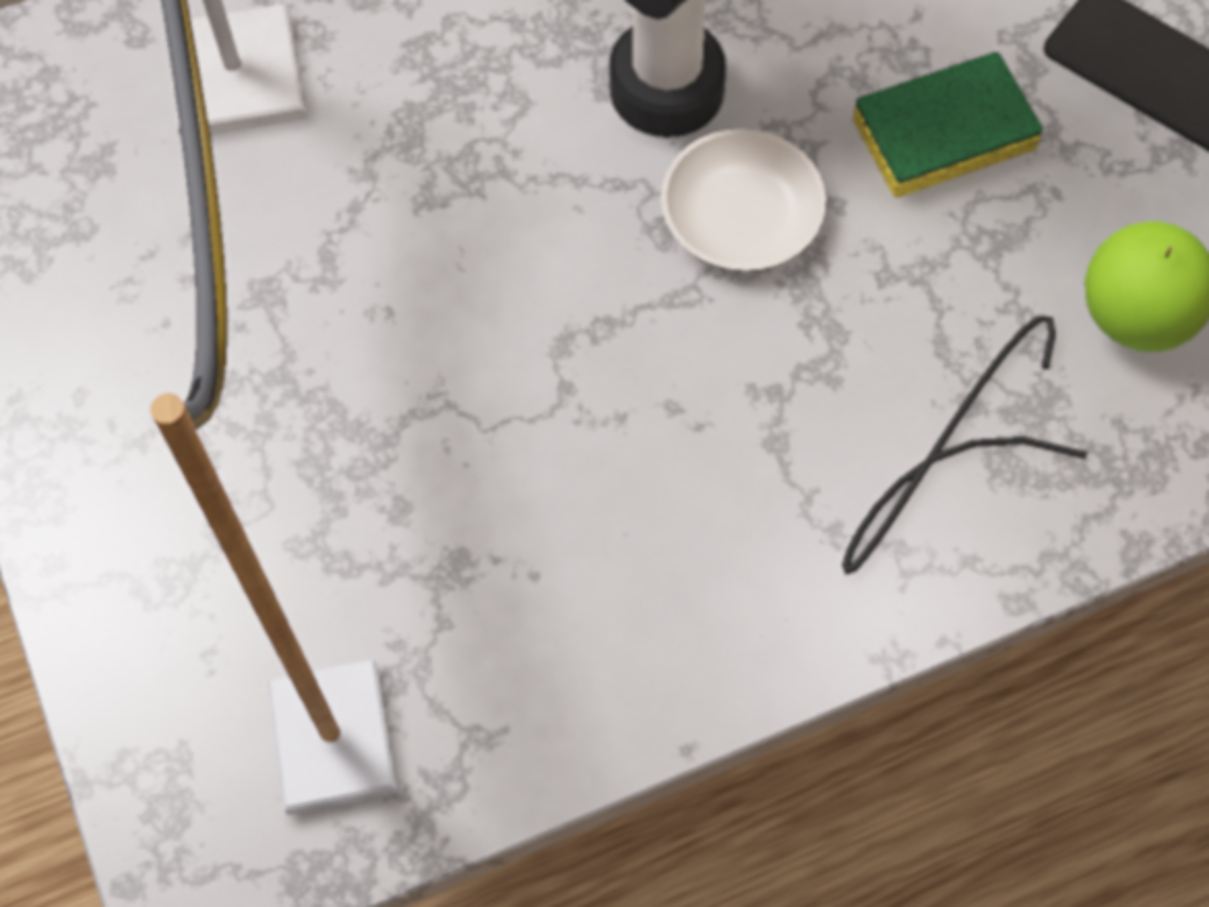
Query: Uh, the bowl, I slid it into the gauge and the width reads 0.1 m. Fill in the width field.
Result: 0.1 m
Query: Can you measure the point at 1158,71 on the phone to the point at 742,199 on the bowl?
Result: 0.3 m
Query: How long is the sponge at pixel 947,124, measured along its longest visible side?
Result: 0.1 m
